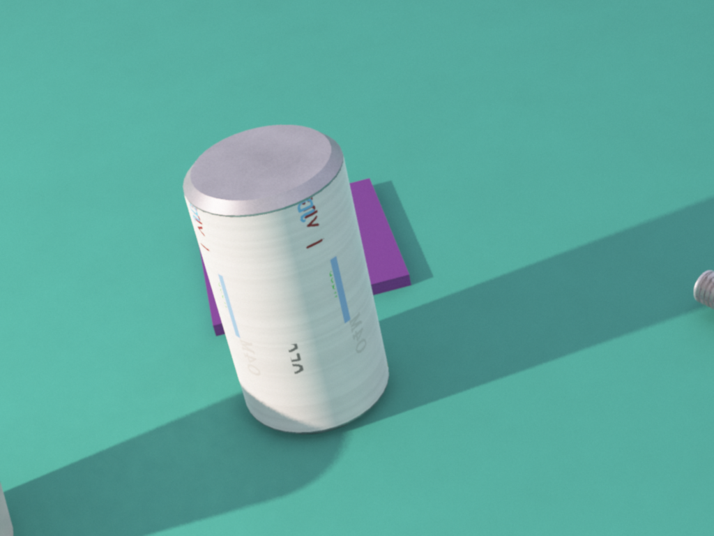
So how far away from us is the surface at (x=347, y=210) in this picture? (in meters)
Around 0.535 m.
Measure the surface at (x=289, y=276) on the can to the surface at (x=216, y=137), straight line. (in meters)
Around 0.311 m.
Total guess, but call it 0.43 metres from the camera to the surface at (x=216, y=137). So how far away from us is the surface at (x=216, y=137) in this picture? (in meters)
Around 0.819 m.
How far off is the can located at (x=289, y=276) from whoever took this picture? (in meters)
Around 0.526 m.
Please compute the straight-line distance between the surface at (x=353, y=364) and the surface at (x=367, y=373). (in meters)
Around 0.011 m.
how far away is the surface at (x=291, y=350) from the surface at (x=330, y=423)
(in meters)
Around 0.044 m.
